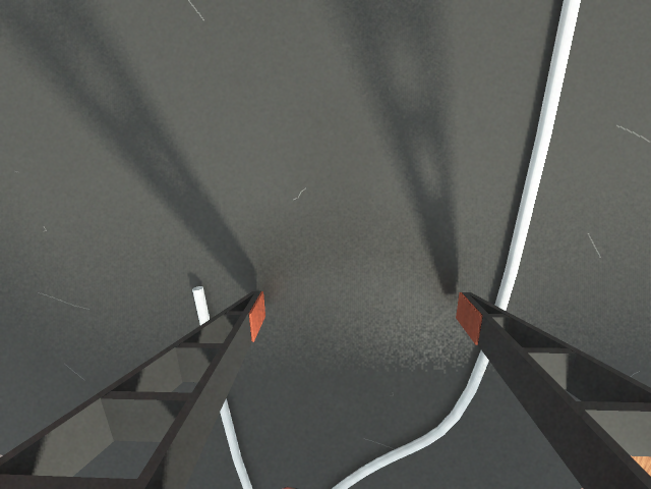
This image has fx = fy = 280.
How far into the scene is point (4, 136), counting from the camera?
It's about 11.6cm away.
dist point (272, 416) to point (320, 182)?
Around 13.2cm.
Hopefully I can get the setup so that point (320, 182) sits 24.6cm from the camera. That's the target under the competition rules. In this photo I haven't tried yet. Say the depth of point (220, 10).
I'd estimate 10cm.
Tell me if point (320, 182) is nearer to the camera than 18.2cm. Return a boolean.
true
